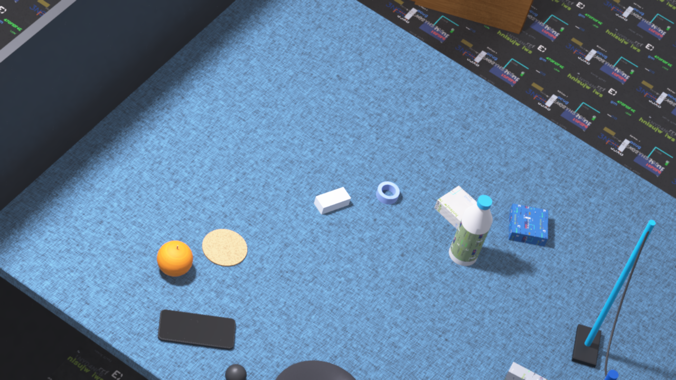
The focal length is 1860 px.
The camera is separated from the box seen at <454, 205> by 4.01m.
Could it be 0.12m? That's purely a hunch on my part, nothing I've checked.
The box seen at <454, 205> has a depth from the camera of 4.01m.
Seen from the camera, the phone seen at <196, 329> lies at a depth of 3.71m.
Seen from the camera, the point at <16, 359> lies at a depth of 4.4m.
